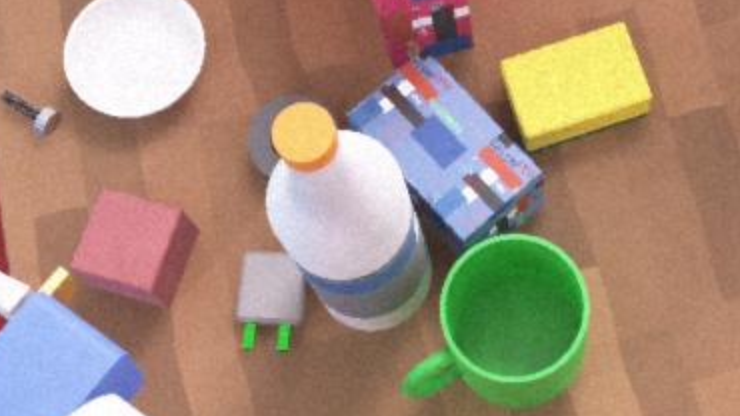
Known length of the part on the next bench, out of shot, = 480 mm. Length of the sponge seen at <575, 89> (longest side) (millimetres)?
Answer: approximately 89 mm
